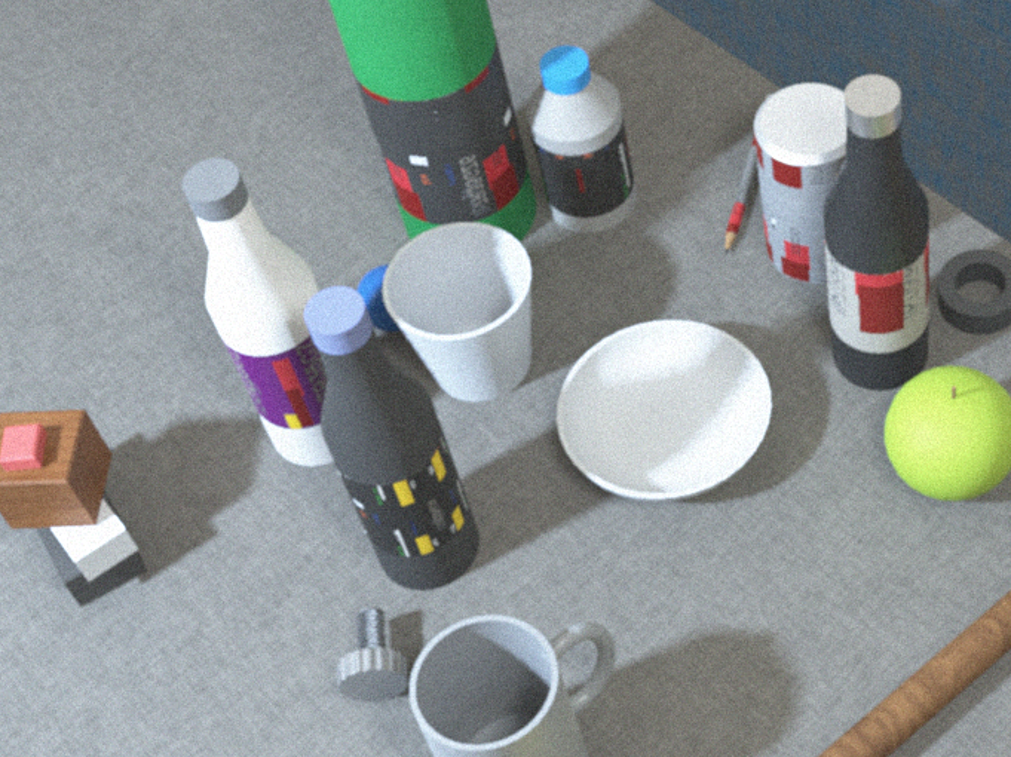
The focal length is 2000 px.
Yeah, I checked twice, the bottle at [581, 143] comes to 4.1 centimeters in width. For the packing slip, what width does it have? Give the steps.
Actual size = 4.1 cm, as given
There's nothing to calculate: the width is 4.1 cm.
